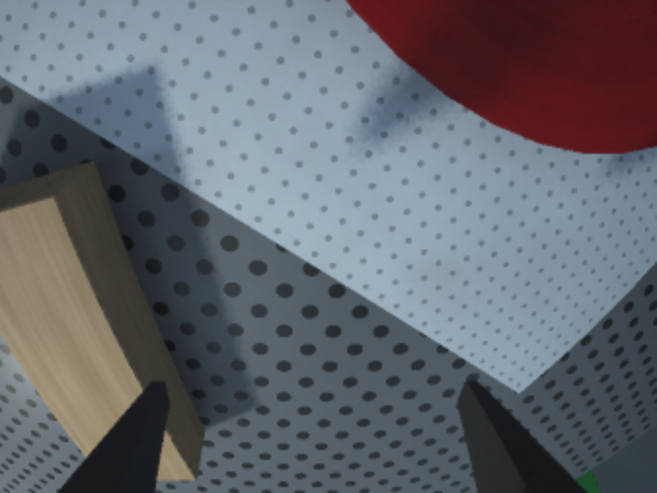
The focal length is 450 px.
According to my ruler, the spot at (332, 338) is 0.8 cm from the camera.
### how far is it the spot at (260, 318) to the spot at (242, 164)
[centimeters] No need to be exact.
7 cm

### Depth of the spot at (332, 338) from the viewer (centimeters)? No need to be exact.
Roughly 20 cm. The 0.8 cm figure must have the wrong number or unit.

